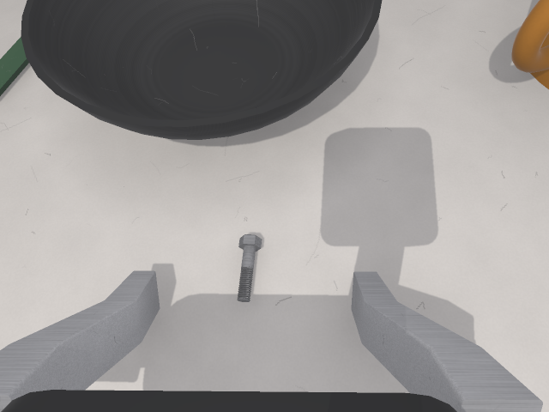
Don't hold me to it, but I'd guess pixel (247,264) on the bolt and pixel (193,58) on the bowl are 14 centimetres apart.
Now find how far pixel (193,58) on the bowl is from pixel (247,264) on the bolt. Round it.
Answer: Roughly 12 centimetres in a straight line.
